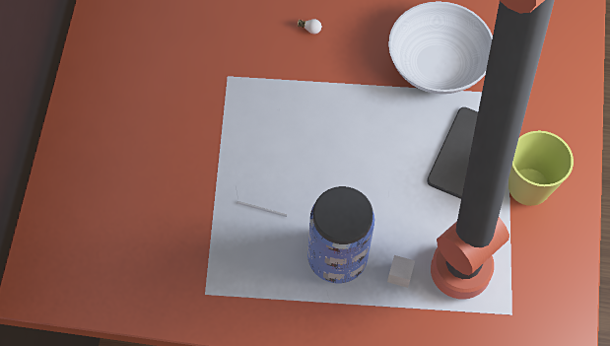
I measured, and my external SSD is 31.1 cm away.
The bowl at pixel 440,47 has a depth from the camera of 184.3 cm.
